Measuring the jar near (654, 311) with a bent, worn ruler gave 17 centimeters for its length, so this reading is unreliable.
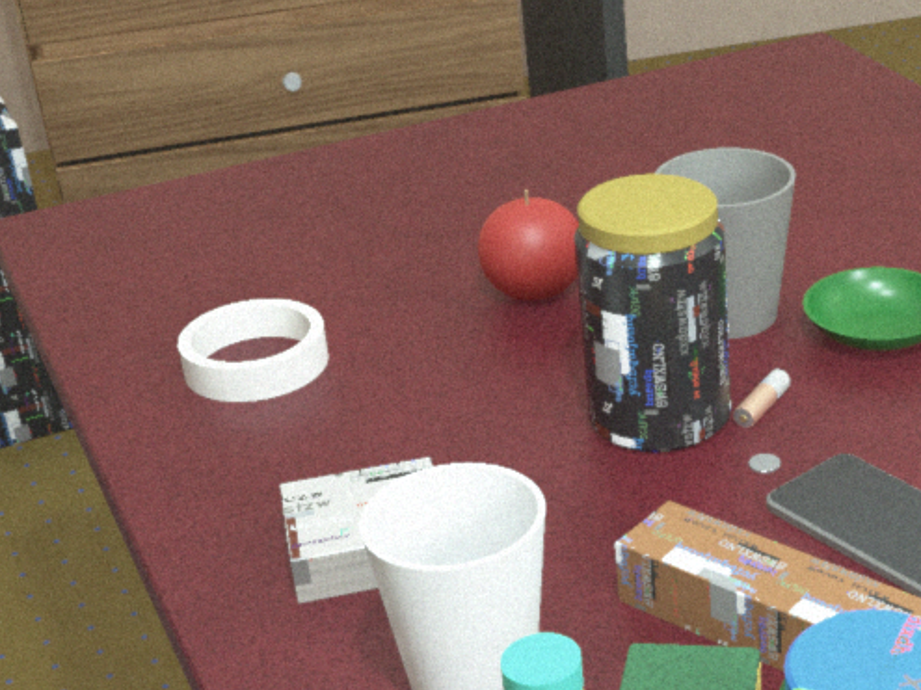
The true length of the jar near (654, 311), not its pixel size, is 16 centimeters.
